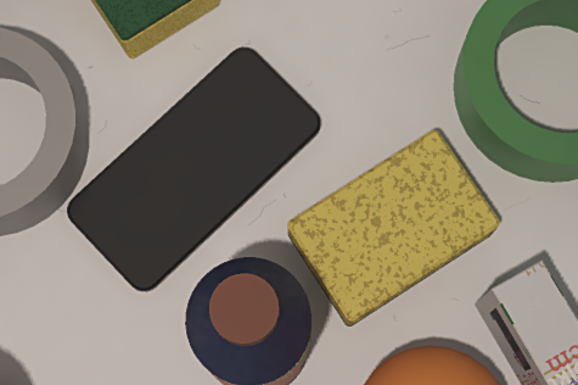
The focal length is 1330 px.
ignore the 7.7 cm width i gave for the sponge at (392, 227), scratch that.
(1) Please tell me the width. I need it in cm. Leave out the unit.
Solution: 6.4
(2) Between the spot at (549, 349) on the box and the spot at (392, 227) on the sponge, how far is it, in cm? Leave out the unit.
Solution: 10.6
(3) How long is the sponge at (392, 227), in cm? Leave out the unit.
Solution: 9.8
